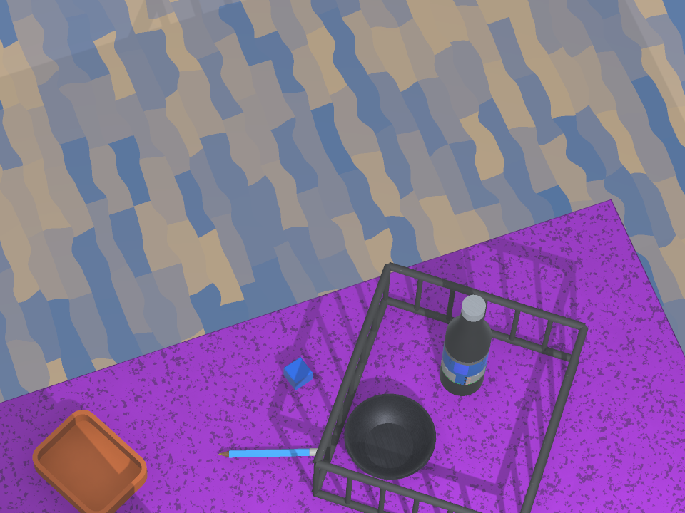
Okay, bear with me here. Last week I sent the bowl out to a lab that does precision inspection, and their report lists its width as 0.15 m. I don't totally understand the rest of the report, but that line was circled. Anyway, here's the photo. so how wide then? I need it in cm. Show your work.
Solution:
Actual size ≈ 15.0 cm, as given
No estimate is needed, so the answer is 15.0 cm.
